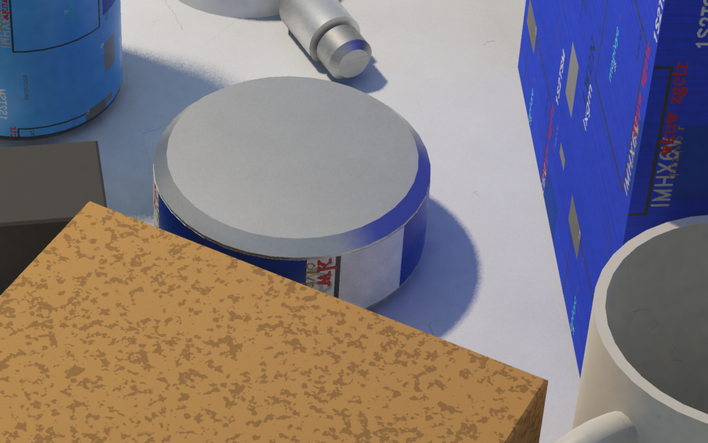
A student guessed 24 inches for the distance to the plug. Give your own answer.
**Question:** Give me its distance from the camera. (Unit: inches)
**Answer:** 30.1 inches.

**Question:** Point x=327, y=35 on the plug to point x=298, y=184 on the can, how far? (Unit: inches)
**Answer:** 4 inches.

